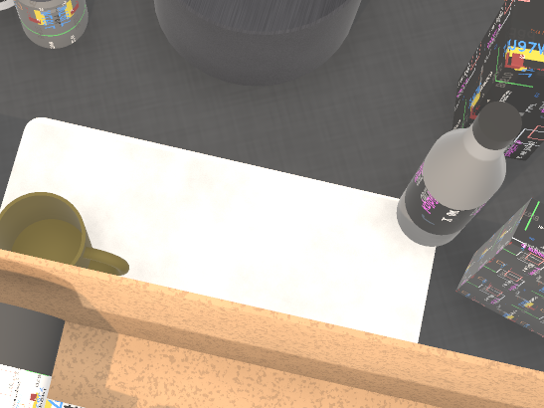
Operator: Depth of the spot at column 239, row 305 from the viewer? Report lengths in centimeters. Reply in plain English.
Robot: It's about 72.6 cm away.
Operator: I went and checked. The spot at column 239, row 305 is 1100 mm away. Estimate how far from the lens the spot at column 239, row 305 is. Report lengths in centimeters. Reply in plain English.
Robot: Depth: 110 cm.
